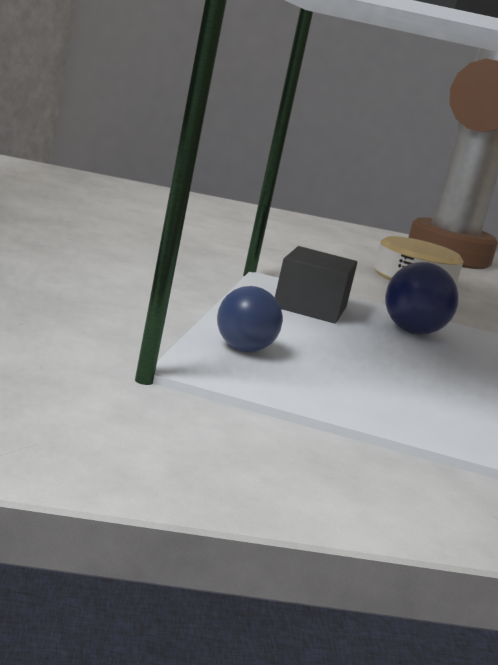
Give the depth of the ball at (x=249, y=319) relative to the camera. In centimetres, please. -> The distance between the lens and the ball at (x=249, y=319) is 60 cm.
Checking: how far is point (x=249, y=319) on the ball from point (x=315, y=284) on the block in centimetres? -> The Euclidean distance from point (x=249, y=319) on the ball to point (x=315, y=284) on the block measures 14.1 cm.
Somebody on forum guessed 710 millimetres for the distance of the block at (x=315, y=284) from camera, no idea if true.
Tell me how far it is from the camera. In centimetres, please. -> The distance from the camera to the block at (x=315, y=284) is 72.8 cm.
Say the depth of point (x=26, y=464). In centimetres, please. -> Point (x=26, y=464) is at a depth of 42.8 cm.
